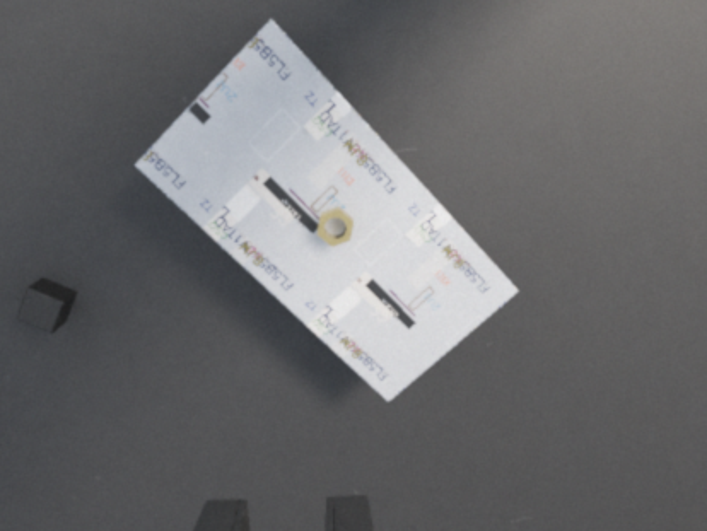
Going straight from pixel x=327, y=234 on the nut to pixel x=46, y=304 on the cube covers 20.1 cm.
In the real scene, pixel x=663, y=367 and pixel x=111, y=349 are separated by 41.4 cm, point to point.
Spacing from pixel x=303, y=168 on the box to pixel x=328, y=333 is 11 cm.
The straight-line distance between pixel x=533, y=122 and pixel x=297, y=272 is 20.1 cm.
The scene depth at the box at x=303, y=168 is 37.3 cm.
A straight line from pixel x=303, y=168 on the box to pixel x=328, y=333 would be 11 cm long.
